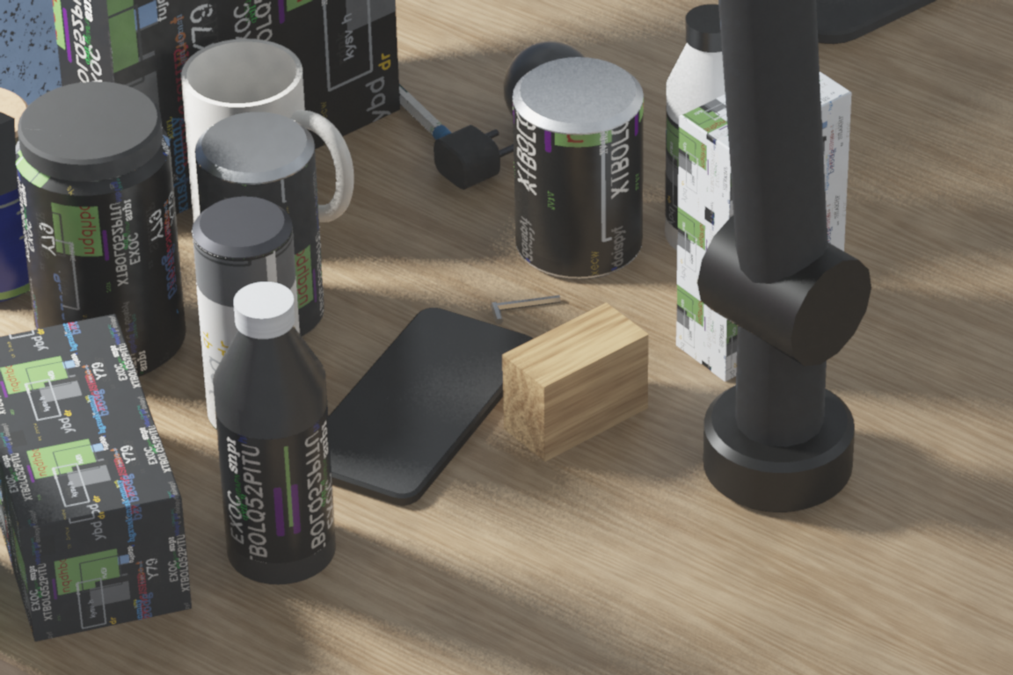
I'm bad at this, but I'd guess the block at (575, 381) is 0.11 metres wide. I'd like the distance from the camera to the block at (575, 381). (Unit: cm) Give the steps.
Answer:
True span ≈ 8.8 cm
Endpoints: (504, 418), (647, 346)
Span in pixels = √((647 - 504)² + (418 - 346)²) = 160 px
Focal length ≈ 3810 px
Depth = focal length × true span / span in pixels = 3810 × 8.8 / 160 = 209.6 cm
